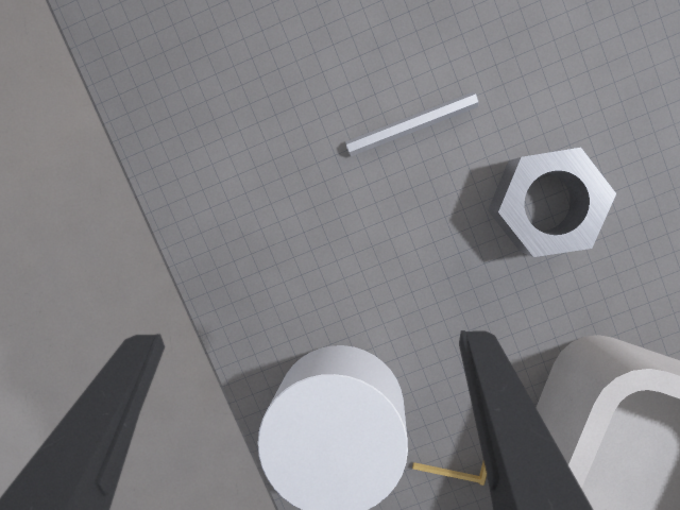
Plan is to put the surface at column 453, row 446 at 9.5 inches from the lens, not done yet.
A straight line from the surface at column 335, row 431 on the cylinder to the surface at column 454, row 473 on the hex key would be 2.8 inches long.
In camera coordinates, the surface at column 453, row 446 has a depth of 9 inches.
